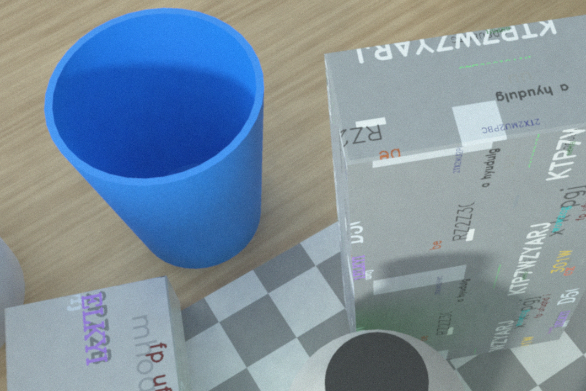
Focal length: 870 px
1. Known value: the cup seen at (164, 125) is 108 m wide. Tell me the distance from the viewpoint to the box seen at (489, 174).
Around 246 mm.
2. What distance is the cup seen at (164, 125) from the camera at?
Around 405 mm.
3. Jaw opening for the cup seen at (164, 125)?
It looks closer to 108 mm, so I'd double-check that 108 m.
